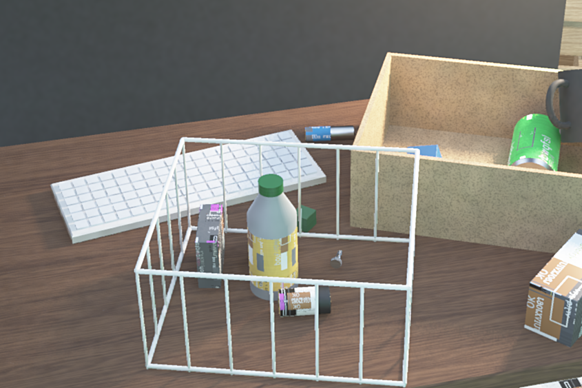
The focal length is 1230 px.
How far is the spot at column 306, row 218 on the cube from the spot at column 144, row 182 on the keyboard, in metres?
approx. 0.24 m

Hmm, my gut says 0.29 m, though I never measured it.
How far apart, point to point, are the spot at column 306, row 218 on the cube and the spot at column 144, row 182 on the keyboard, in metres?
approx. 0.24 m

